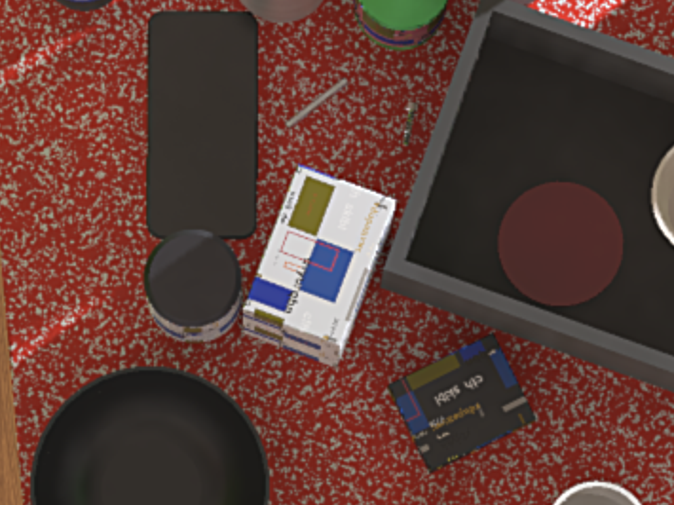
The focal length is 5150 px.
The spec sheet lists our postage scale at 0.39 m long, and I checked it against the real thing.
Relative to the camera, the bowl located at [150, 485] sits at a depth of 3.55 m.
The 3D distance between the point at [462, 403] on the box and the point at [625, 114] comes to 0.23 m.
